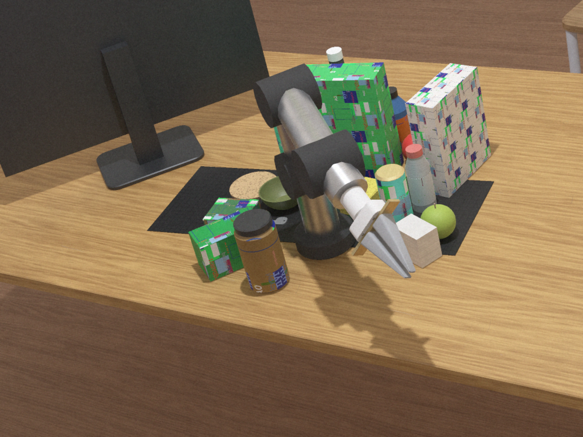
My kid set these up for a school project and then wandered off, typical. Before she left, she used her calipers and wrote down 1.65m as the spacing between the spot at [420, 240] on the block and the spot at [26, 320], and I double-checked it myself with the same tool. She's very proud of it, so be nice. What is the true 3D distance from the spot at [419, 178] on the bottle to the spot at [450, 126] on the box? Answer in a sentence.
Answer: The Euclidean distance from the spot at [419, 178] on the bottle to the spot at [450, 126] on the box measures 0.11m.
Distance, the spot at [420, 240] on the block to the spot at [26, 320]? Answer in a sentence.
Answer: Between the spot at [420, 240] on the block and the spot at [26, 320], the distance is 1.65m.
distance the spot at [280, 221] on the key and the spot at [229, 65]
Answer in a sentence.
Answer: The Euclidean distance from the spot at [280, 221] on the key to the spot at [229, 65] measures 0.45m.
